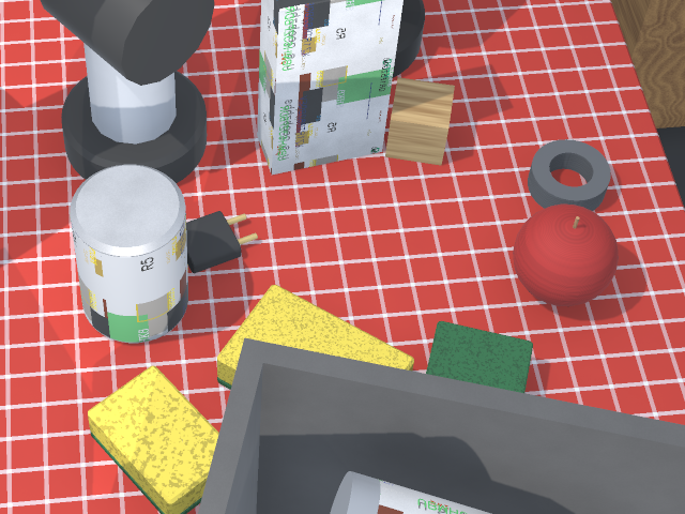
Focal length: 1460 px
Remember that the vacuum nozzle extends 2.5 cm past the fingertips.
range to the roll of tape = 108 cm
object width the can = 7 cm
